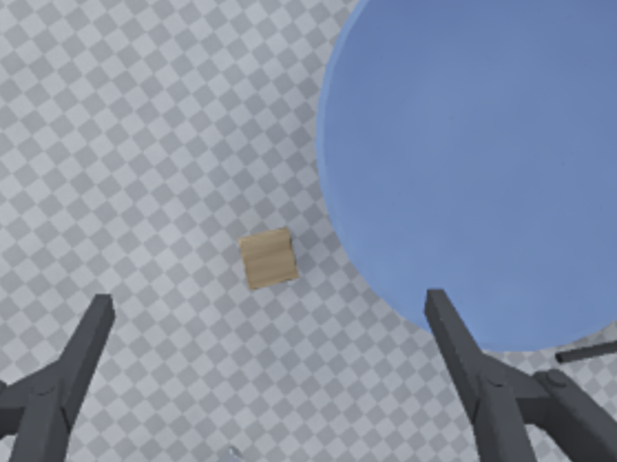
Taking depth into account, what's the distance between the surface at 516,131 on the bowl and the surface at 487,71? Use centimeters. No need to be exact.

3

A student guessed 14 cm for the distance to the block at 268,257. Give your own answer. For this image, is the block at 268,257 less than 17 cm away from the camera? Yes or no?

no

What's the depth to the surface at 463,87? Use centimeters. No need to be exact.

23

